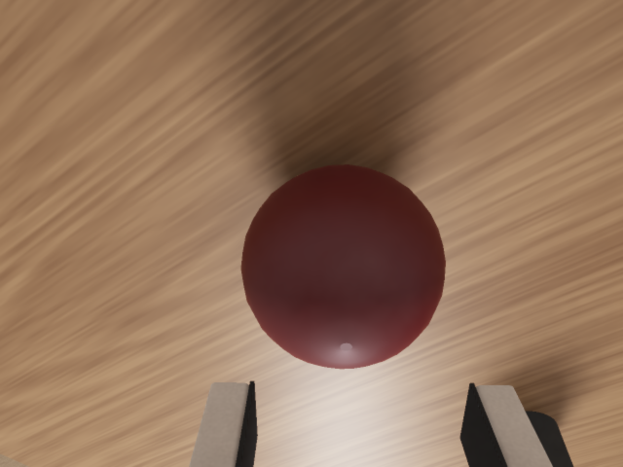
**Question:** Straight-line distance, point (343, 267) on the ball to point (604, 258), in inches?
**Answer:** About 4.5in

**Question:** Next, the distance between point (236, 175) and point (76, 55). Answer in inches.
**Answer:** About 2.1in

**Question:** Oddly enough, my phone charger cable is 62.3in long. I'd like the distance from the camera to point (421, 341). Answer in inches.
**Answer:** About 8.2in

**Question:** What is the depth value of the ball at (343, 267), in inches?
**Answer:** About 4.5in

